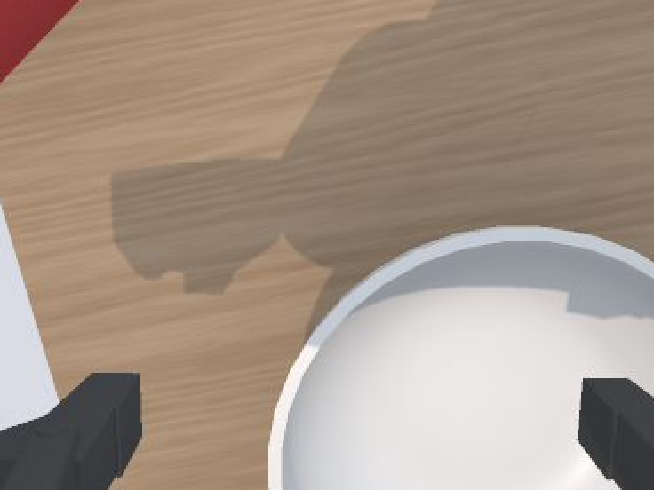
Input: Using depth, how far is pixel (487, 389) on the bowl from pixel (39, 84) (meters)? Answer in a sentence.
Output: The distance is about 0.139 m.
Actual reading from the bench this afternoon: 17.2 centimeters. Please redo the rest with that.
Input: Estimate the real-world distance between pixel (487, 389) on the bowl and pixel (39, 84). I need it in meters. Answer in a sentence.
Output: The answer is 0.172 m.
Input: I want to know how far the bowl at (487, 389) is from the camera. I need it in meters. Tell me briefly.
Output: 0.231 m.
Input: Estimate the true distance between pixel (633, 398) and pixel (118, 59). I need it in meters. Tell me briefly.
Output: 0.169 m
